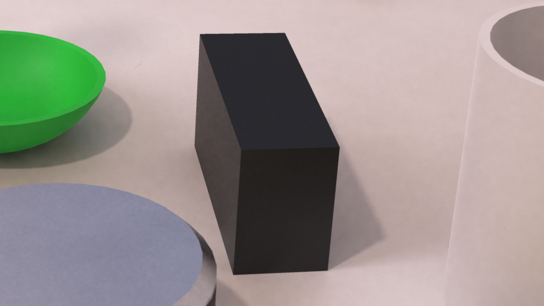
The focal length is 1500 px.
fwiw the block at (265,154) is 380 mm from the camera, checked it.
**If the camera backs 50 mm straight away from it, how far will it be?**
430 mm

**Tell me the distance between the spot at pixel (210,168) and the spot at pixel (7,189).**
78 mm

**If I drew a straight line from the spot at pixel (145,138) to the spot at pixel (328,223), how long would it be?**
90 mm

